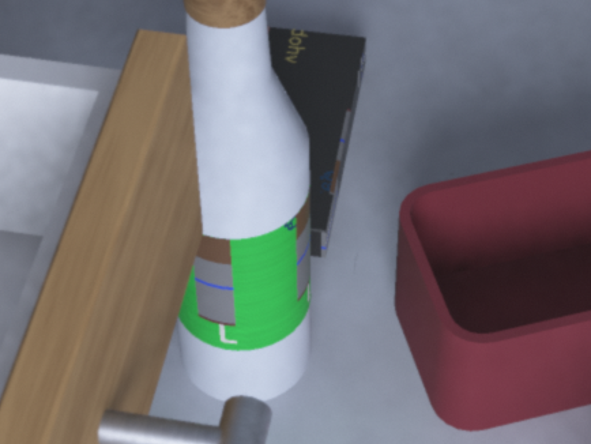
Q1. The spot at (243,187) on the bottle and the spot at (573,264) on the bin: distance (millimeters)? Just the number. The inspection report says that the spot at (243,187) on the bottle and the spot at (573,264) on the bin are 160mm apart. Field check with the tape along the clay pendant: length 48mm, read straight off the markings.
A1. 160

